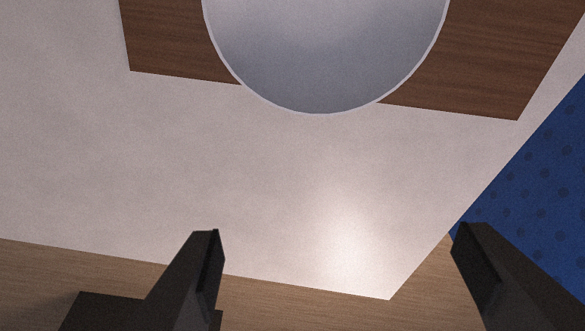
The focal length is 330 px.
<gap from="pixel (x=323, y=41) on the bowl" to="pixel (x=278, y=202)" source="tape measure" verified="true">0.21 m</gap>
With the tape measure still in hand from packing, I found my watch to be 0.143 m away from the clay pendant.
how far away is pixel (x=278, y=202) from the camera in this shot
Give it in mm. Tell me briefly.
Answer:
The depth is 429 mm.
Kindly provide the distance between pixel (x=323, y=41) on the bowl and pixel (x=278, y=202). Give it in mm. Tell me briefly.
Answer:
210 mm, as you mentioned.
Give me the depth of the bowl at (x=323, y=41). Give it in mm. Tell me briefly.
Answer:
The depth is 301 mm.
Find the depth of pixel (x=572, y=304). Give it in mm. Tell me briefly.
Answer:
60 mm.
